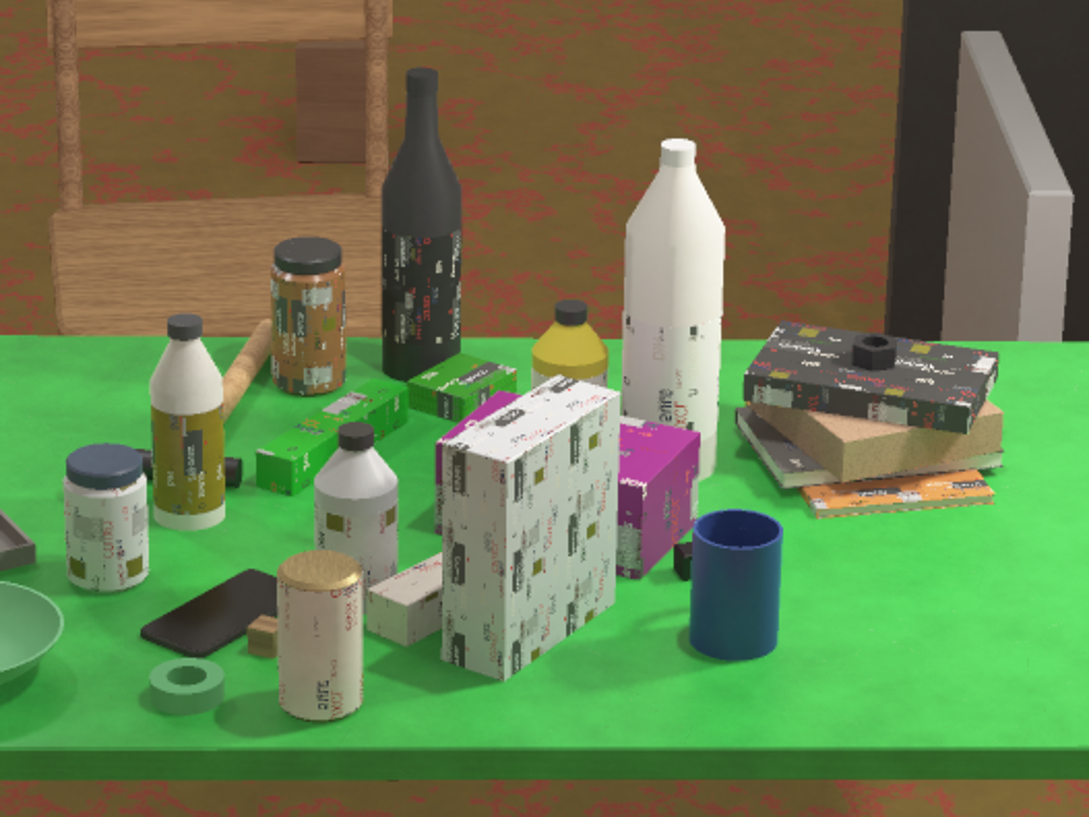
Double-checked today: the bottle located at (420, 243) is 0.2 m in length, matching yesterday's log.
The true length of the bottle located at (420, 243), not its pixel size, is 0.2 m.
